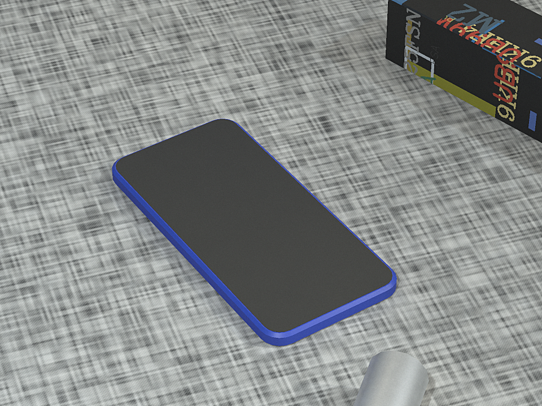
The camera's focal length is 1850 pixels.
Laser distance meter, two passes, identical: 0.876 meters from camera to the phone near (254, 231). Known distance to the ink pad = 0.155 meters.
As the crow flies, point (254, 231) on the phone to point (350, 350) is 0.084 meters.
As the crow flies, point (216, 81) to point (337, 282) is 0.176 meters.
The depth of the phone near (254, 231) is 0.876 meters.
